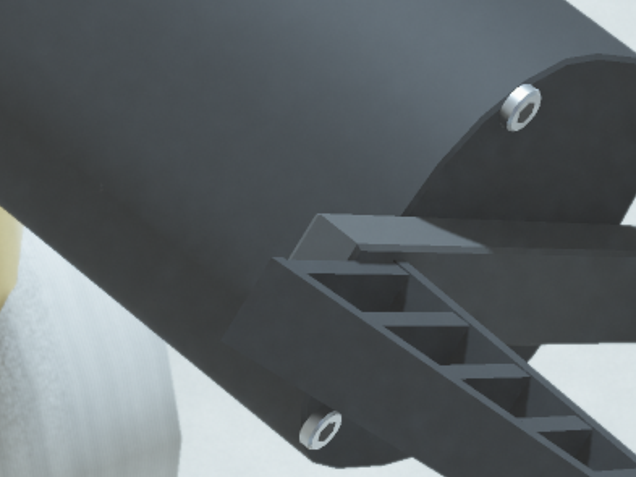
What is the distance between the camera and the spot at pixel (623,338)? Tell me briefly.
It's about 51.1 centimetres away.
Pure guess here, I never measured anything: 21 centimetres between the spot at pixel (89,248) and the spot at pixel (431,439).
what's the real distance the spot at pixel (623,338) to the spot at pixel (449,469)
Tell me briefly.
I'd say 8.4 centimetres.
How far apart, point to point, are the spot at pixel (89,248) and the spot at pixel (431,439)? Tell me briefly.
It's about 6.8 centimetres.
